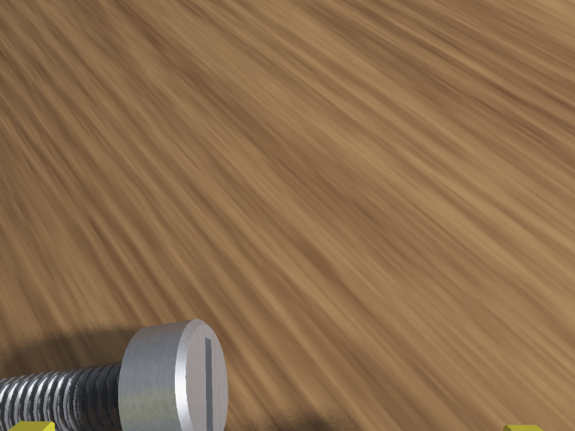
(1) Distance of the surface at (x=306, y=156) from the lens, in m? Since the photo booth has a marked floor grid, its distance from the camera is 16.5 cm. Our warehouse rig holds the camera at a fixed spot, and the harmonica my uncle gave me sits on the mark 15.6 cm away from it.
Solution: It's 0.165m away.
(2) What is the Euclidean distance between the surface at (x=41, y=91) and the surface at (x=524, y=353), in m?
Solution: It comes to 0.224m.
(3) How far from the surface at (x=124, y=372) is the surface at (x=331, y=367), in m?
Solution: It comes to 0.057m.
